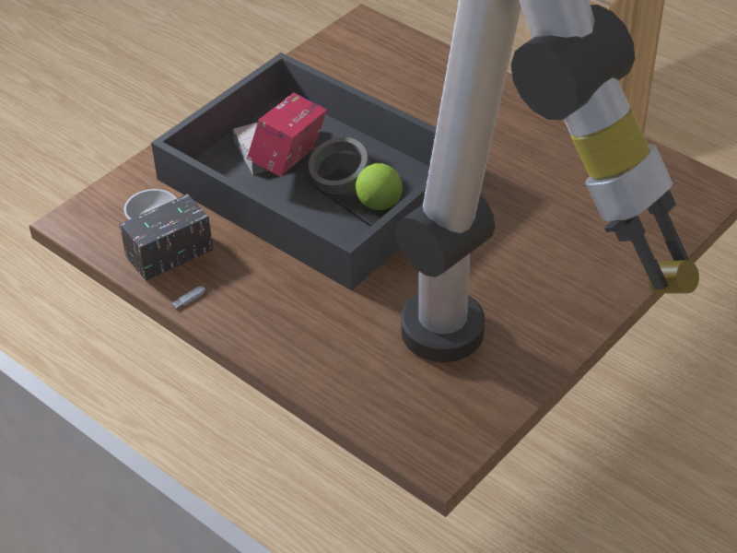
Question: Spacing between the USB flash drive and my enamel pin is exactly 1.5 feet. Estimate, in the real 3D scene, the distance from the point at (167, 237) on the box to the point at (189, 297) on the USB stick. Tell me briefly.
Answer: 0.3 feet

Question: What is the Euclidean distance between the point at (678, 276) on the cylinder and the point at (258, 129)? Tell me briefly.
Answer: Just about 2.6 feet.

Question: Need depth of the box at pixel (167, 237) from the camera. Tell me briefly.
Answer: Approximately 6.5 feet.

